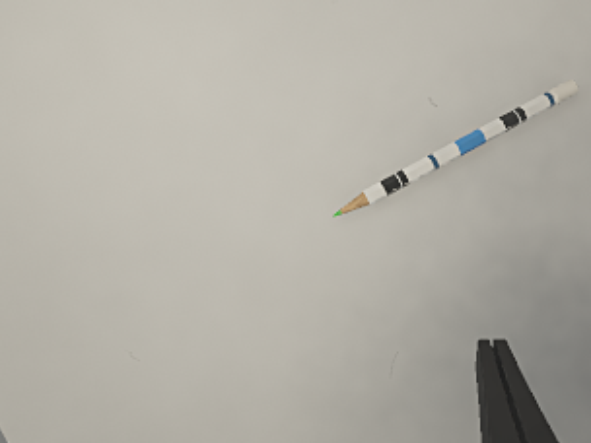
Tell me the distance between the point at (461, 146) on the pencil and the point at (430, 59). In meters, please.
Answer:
0.042 m
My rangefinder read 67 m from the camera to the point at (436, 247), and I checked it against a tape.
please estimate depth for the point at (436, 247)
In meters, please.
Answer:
I think there's been a mix-up: it looks like 0.217 m, not 67 m.
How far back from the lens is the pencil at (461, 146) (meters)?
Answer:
0.197 m
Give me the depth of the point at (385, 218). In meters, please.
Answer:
0.213 m
